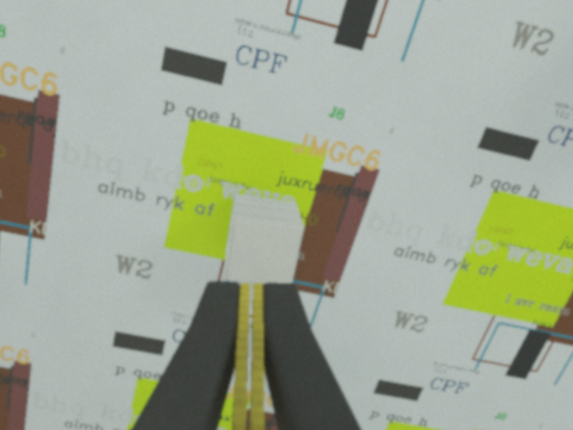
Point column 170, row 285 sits 0.298 m from the camera.
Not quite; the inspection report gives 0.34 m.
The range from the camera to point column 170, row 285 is 0.34 m.
